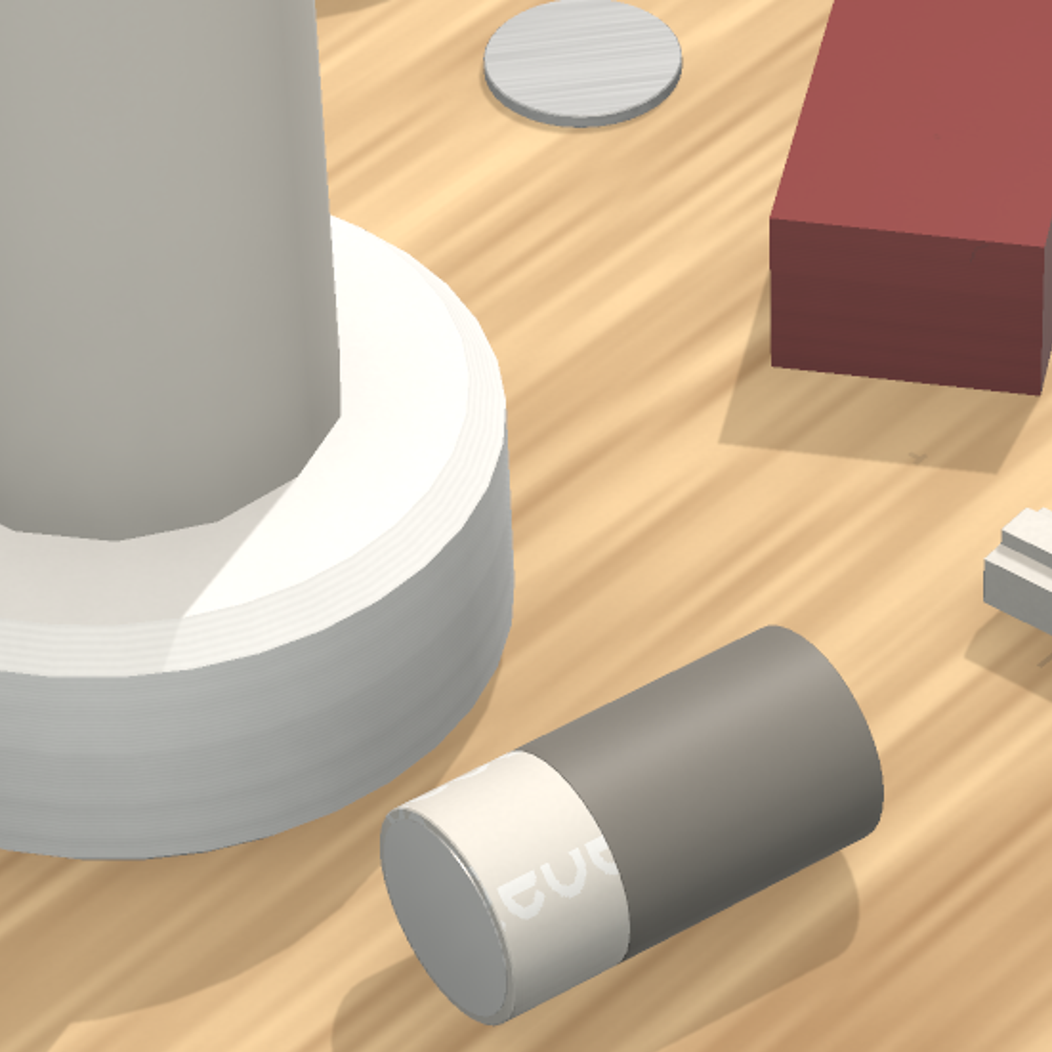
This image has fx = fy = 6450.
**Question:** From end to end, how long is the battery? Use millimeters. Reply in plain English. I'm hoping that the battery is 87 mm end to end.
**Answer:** 55 mm end to end.

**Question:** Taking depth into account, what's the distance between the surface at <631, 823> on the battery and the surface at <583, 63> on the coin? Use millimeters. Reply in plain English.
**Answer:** About 166 mm.

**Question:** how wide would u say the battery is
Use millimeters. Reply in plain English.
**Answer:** 25 mm wide.

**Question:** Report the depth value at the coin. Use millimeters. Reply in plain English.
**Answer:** Around 826 mm.

